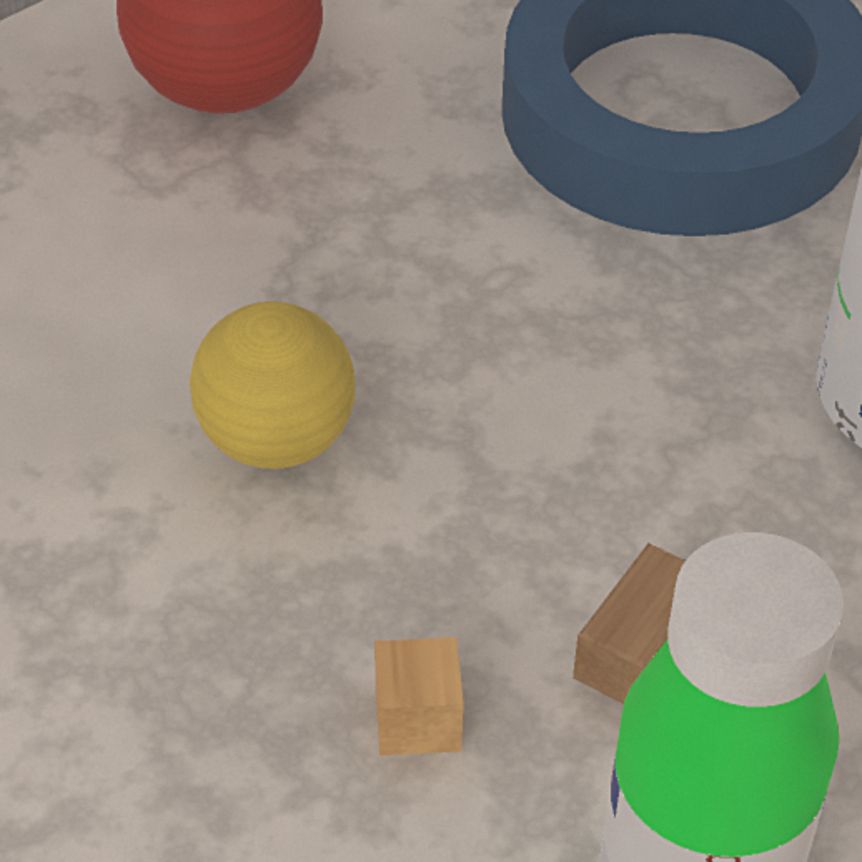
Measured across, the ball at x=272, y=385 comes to 4.3 cm.
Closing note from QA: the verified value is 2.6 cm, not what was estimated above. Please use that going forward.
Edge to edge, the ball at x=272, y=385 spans 2.6 cm.
